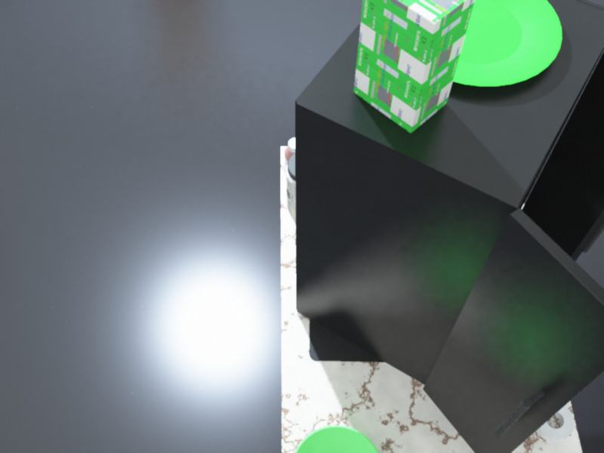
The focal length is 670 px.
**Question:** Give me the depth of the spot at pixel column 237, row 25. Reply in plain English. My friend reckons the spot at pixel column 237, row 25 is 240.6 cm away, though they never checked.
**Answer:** The camera is 288.6 cm from the spot at pixel column 237, row 25.

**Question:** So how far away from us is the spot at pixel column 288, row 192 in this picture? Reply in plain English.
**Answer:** Estimated at 136.1 cm.

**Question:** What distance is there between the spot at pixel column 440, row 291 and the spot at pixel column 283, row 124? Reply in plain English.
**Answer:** 173.9 cm or so.

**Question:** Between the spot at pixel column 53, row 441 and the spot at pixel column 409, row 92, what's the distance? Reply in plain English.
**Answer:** Around 167.8 cm, point to point.

